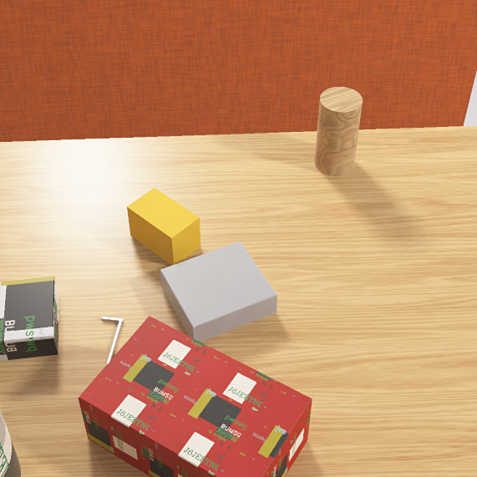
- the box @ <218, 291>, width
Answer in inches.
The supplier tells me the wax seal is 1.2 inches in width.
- 4 inches.
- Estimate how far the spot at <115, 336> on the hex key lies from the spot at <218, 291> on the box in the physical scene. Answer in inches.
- 4 inches.
